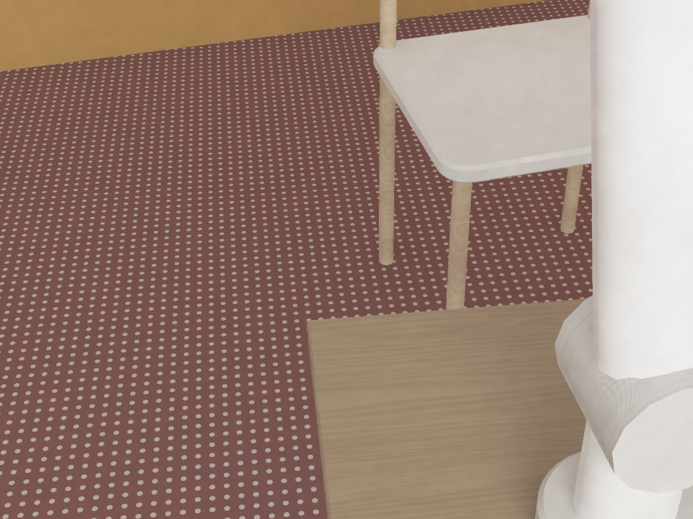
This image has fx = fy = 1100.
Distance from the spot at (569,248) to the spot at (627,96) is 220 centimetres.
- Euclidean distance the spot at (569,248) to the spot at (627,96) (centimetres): 220
